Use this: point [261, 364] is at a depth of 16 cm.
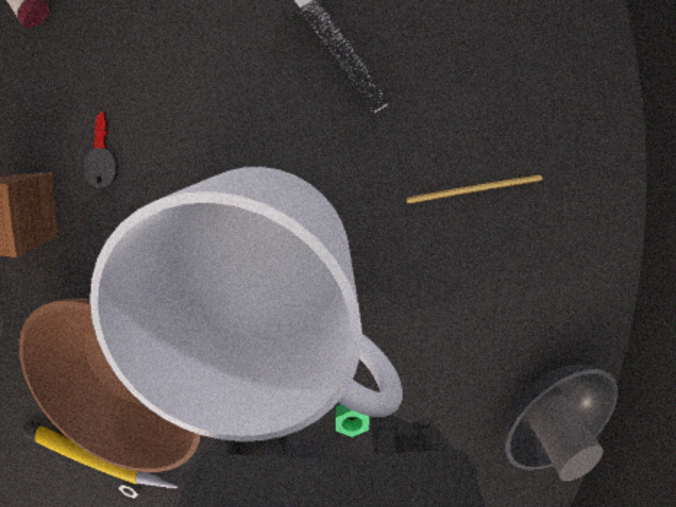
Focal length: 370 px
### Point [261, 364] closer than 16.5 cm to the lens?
yes

